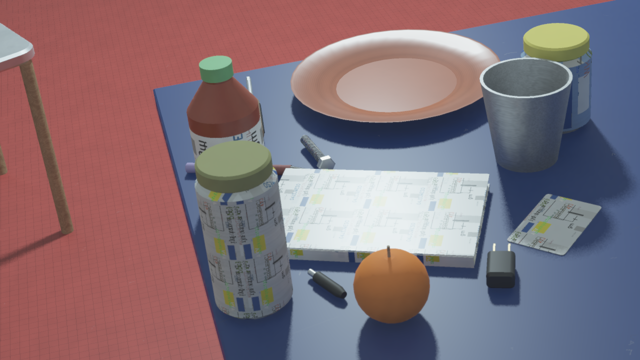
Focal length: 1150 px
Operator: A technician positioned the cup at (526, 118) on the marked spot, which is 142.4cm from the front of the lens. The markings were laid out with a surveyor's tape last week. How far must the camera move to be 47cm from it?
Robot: 95.4cm.
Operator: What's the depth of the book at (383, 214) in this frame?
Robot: ~139.7cm.
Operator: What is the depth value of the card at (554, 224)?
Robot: ~136.8cm.
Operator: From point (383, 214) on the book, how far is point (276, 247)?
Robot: ~20.7cm.
